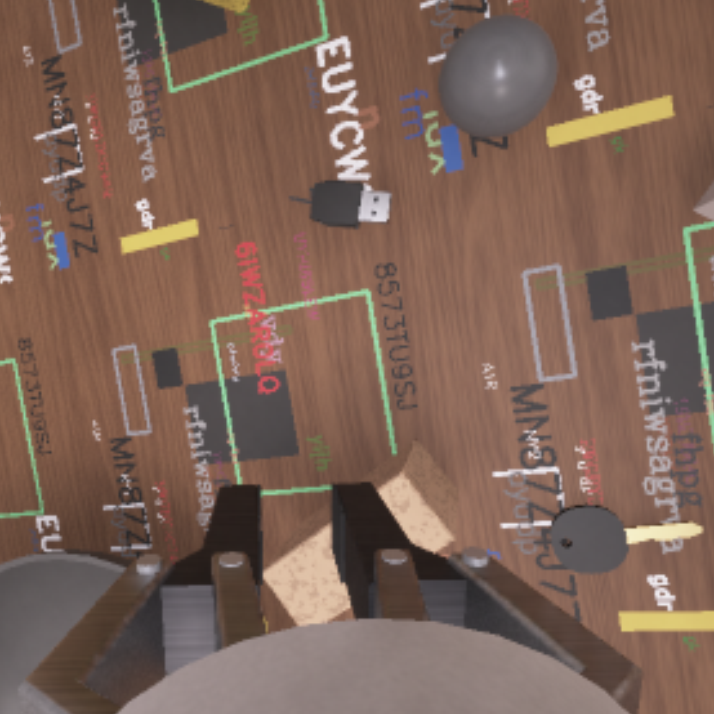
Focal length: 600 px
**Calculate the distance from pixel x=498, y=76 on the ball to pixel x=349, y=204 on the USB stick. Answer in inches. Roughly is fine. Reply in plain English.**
Close to 3 inches.

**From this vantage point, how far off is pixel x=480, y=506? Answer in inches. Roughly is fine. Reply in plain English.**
Its depth is about 10 inches.

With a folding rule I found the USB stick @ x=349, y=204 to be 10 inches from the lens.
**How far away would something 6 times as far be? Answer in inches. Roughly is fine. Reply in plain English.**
That comes to 60 inches.

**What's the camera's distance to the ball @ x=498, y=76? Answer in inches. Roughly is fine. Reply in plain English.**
The camera is 8 inches from the ball @ x=498, y=76.

